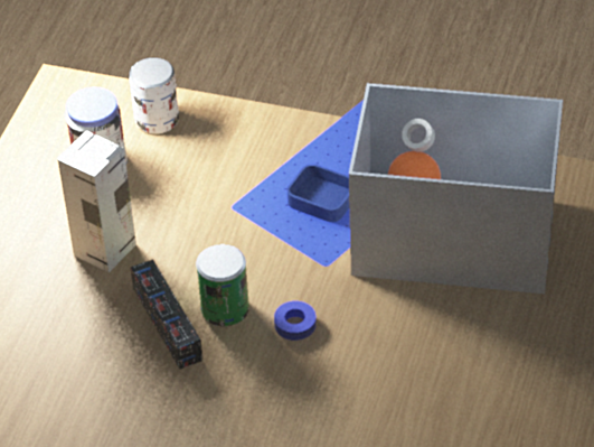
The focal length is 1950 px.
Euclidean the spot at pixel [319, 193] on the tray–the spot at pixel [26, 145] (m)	0.5
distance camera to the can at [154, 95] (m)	3.2
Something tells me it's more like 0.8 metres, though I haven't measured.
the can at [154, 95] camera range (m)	3.2
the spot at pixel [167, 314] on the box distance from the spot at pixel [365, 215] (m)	0.3
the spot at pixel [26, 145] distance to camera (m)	3.3
